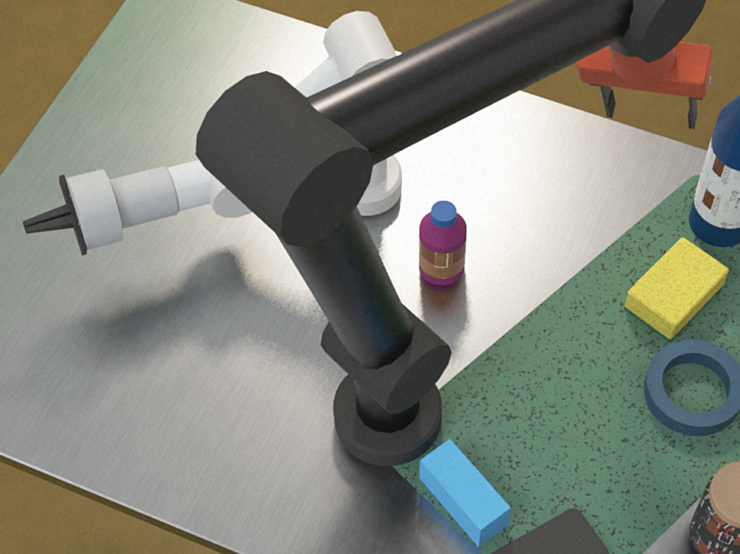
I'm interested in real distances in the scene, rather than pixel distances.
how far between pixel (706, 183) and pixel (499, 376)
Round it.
roughly 0.3 metres
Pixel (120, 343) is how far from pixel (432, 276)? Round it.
That's roughly 0.4 metres.
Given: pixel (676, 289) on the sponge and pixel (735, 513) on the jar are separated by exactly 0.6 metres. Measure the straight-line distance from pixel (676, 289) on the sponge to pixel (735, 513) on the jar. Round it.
That's given as 0.6 metres.
